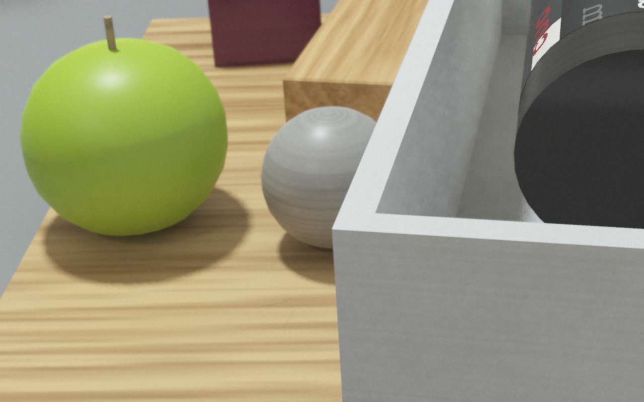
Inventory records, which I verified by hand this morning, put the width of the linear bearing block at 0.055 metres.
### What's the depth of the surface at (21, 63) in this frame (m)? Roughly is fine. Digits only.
0.52

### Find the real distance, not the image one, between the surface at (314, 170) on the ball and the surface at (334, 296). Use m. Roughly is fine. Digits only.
0.04

